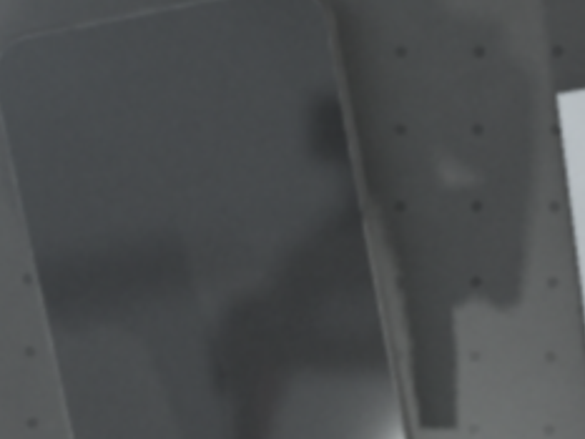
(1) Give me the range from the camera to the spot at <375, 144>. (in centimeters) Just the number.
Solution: 16
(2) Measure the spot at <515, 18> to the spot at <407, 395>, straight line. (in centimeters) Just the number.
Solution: 8.4
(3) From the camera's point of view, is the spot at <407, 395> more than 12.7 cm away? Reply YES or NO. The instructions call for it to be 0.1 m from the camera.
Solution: YES
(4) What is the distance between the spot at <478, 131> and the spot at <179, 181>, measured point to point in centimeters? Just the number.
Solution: 6.3
